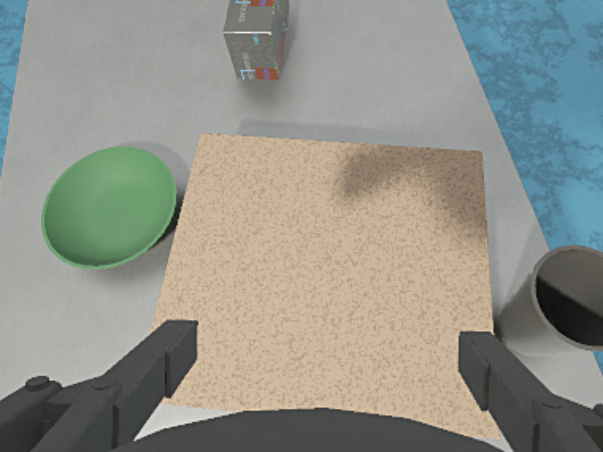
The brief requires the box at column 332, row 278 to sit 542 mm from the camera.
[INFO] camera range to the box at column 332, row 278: 356 mm
